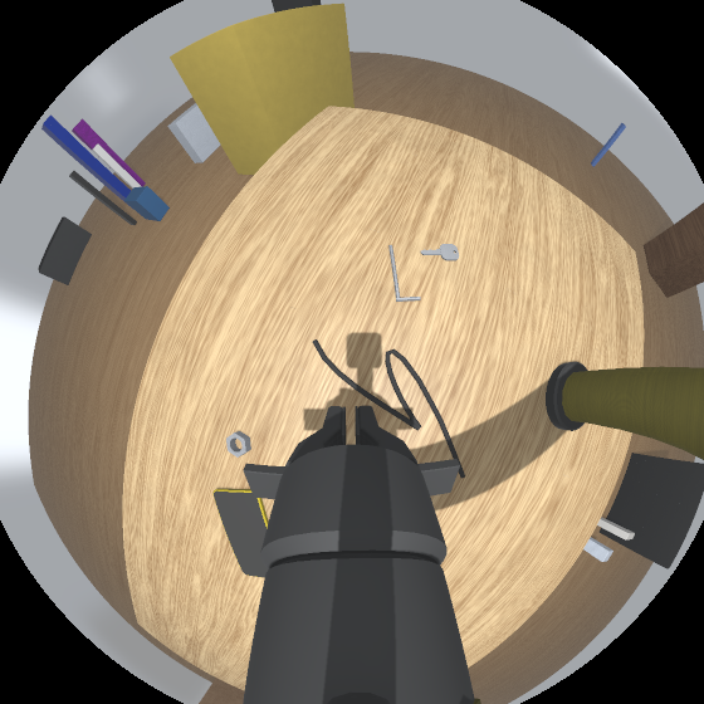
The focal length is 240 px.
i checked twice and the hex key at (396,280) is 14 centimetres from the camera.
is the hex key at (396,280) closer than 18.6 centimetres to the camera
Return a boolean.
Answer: true
